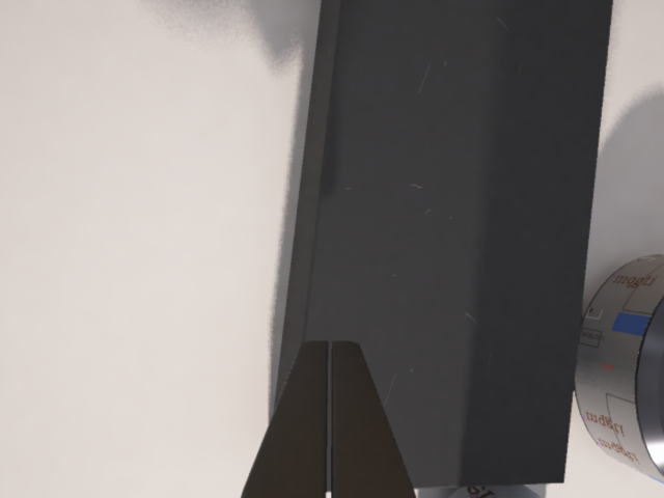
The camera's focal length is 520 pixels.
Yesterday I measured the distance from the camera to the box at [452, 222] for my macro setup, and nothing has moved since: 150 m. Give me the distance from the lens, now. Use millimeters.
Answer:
It looks closer to 152 mm, so I'd double-check that 150 m.
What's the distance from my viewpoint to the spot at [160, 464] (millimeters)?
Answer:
148 mm
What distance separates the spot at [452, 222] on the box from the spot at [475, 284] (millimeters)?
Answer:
20 mm
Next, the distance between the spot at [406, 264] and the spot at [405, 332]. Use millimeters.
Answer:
20 mm
